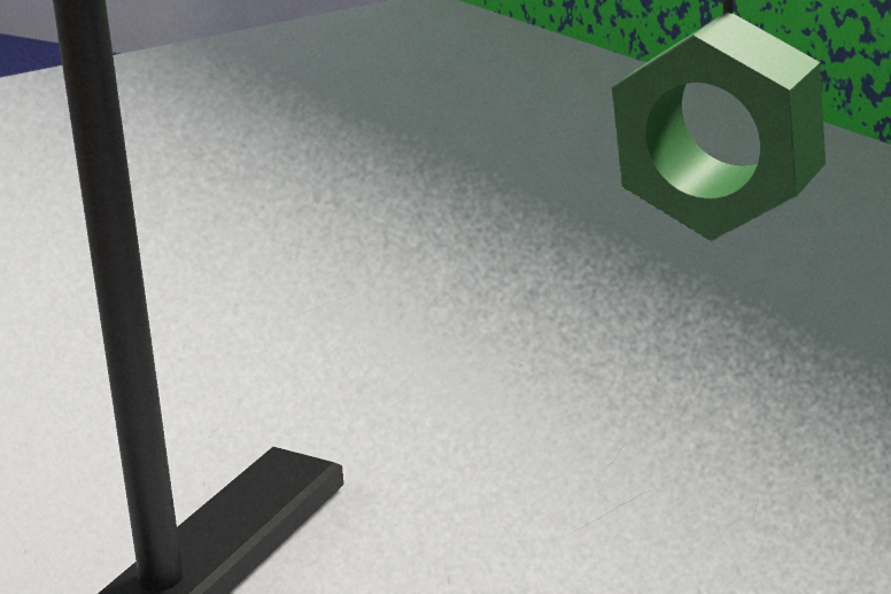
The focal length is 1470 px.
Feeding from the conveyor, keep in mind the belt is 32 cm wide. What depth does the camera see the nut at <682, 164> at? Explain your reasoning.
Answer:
Real size ≈ 4.7 cm
Opposite edges: (626, 189), (819, 67)
Size in the image = √((819 − 626)² + (189 − 67)²) = 228 px
Depth = focal length × real size ÷ size in the image = 1470 × 4.7 ÷ 228 = 30.3 cm
